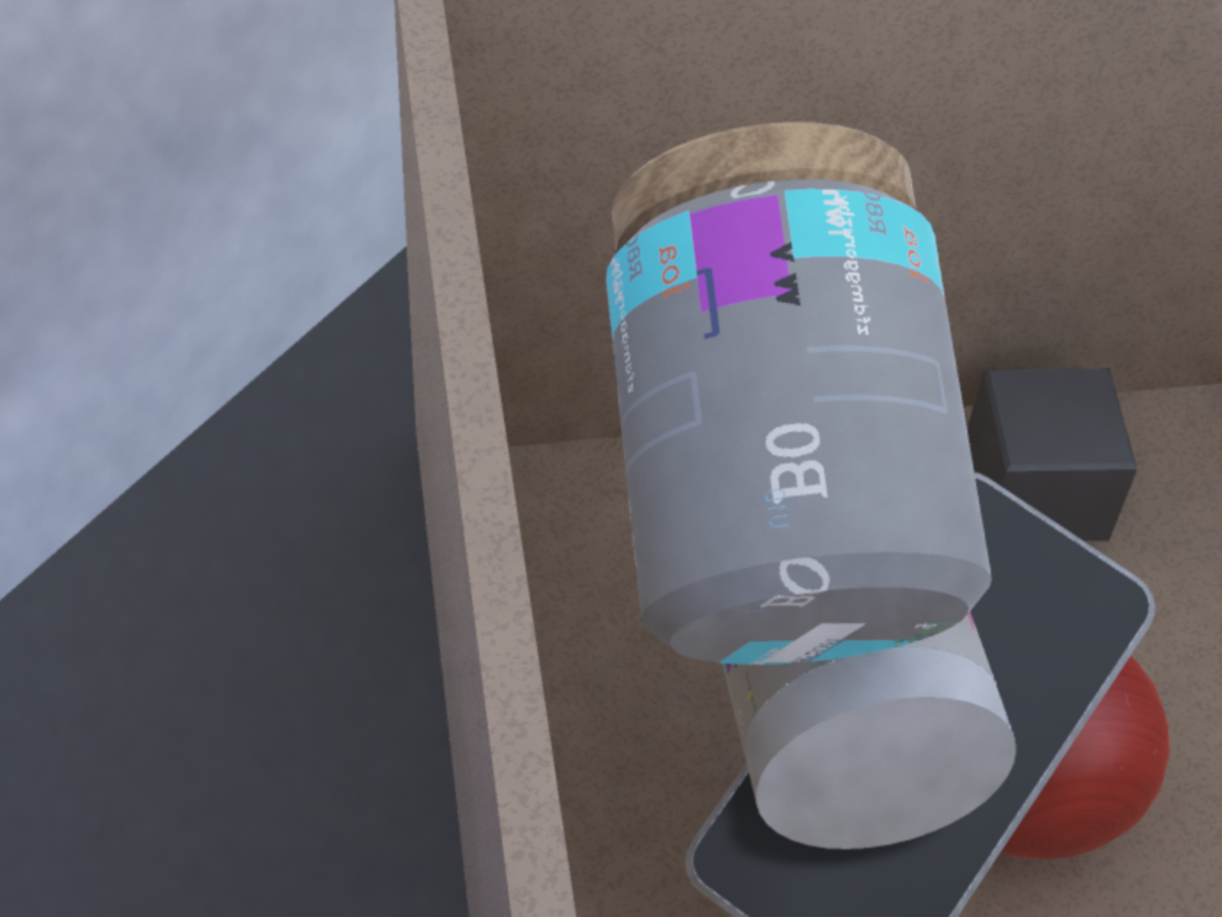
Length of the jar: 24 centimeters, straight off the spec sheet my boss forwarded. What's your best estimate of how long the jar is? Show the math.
Physical span ≈ 24.0 cm, as given
There's nothing to calculate: the length is 24.0 cm.
